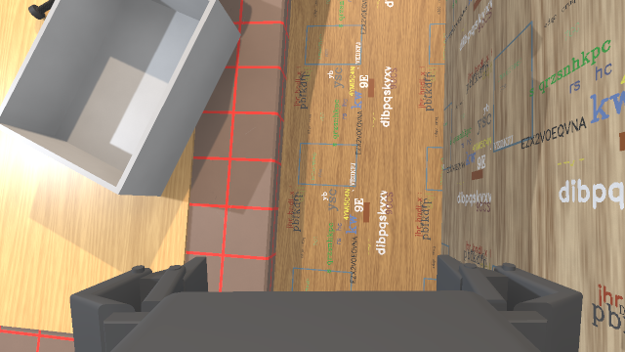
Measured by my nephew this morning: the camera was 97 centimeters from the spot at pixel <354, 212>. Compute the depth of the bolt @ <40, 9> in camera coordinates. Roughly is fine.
approx. 31 centimeters
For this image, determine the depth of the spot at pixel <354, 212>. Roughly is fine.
97 centimeters
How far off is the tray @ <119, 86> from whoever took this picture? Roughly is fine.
approx. 30 centimeters
